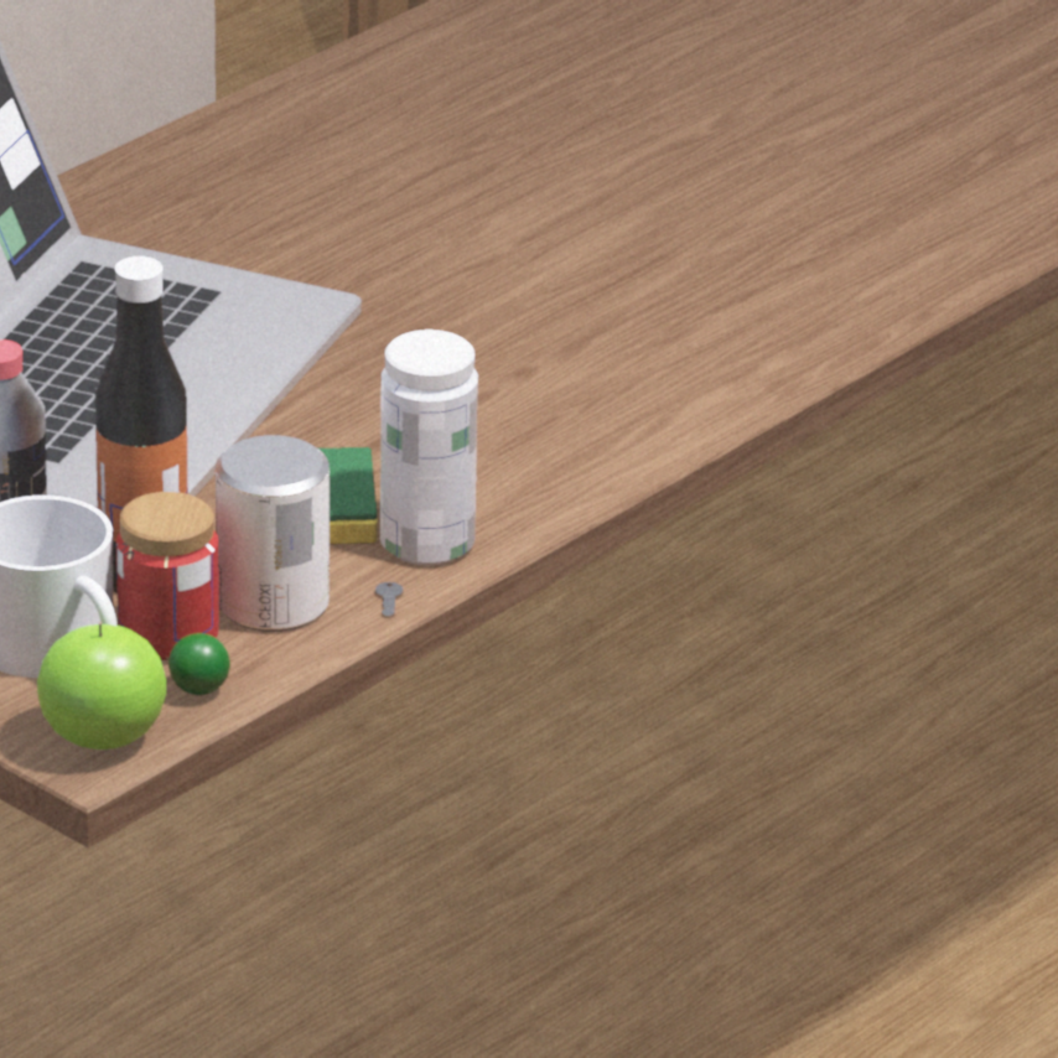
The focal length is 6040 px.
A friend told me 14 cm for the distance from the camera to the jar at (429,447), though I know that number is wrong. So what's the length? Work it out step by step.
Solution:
Depth ≈ 399.6 cm
Opposite edges: (426, 564), (430, 331)
Apparent size = √((430 − 426)² + (564 − 331)²) = 233 px
Real size = depth × apparent size ÷ focal length = 399.6 × 233 ÷ 6040 = 15.4 cm
